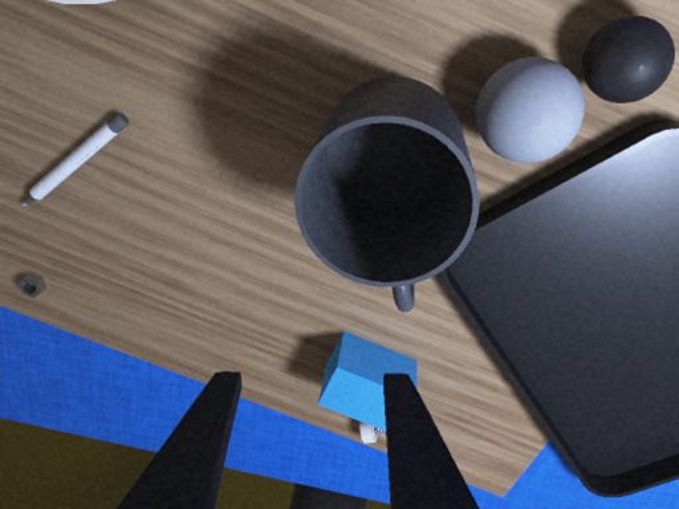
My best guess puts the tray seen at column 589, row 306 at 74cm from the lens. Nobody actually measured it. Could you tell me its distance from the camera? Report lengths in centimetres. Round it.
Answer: About 39cm
